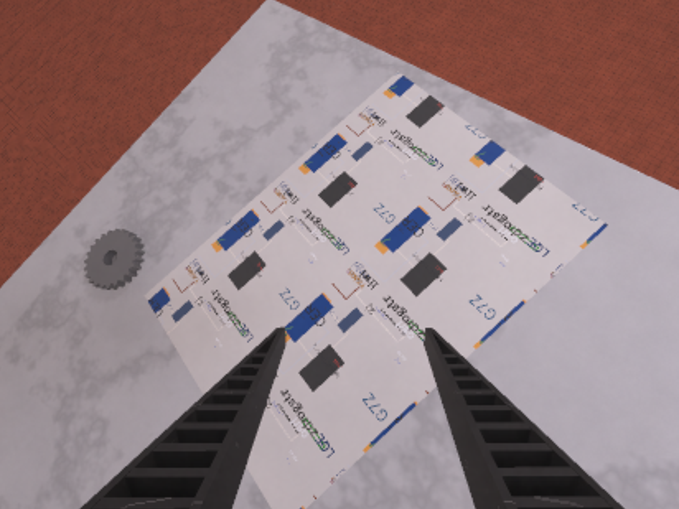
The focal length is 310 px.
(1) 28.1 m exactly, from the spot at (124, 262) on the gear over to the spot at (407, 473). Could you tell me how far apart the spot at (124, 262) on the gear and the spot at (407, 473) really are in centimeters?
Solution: Roughly 28.1 cm. The 28.1 m figure must have the wrong number or unit.
